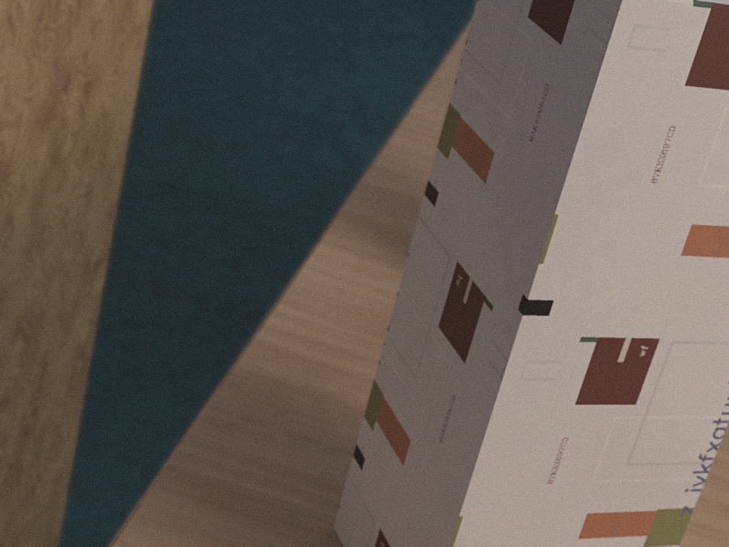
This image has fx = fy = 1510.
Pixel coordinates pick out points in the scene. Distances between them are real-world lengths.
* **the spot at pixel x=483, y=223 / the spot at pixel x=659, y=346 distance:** 5.5 cm.
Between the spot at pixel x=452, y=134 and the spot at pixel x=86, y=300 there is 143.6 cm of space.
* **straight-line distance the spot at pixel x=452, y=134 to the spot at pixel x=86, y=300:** 143.6 cm.
